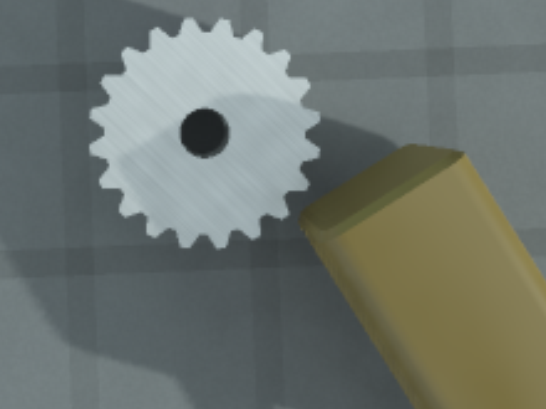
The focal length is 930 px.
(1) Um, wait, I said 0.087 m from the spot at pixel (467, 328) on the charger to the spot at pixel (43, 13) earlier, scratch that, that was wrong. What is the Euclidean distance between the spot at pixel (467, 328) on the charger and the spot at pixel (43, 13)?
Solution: roughly 0.081 m
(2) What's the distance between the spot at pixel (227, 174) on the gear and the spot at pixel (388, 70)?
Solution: ~0.036 m
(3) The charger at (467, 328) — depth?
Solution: That's 0.13 m.
